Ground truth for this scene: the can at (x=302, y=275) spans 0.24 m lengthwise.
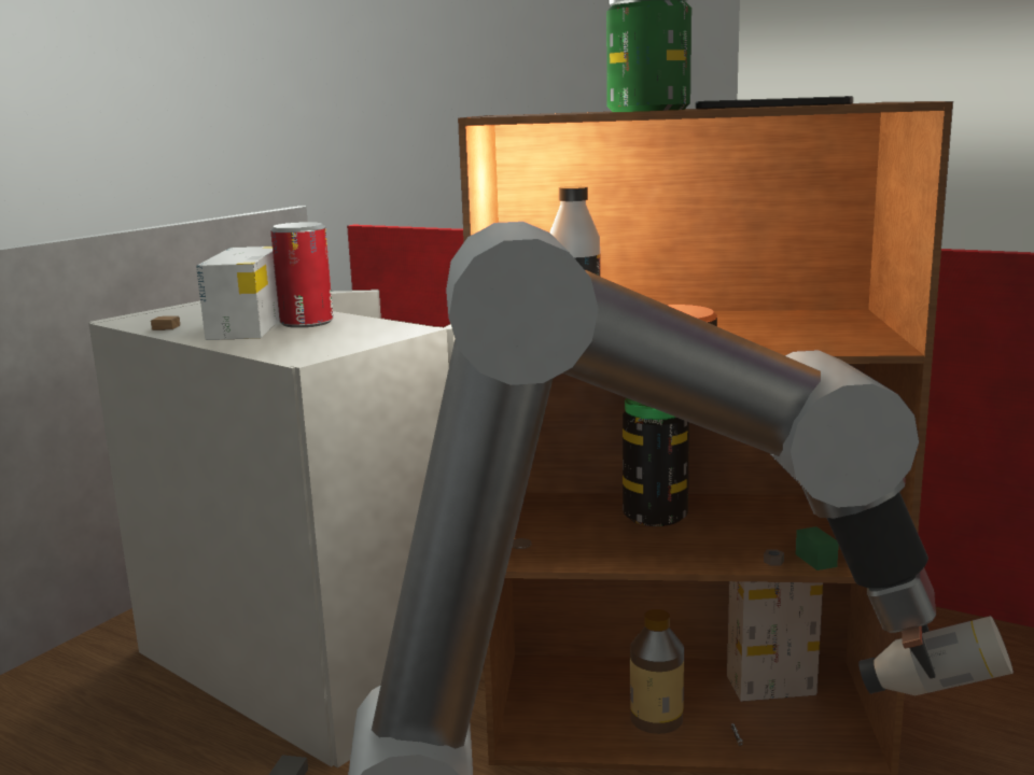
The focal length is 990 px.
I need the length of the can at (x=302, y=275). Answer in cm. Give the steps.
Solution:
Real span = 24.0 cm (your figure)
No estimate is needed, so the answer is 24.0 cm.
